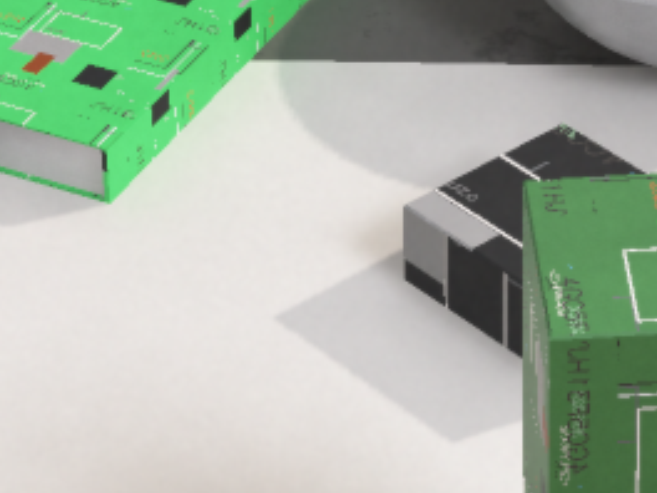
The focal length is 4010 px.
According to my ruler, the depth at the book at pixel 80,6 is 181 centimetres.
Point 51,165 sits 174 centimetres from the camera.
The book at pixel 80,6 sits 181 centimetres from the camera.
